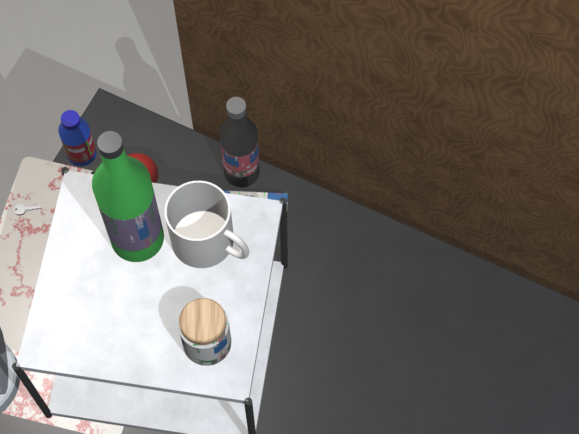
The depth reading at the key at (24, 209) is 214 cm.
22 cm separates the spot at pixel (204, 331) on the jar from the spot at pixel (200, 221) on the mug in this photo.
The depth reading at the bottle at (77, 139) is 208 cm.
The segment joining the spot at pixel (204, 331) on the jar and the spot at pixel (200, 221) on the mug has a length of 22 cm.
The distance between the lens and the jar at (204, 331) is 167 cm.
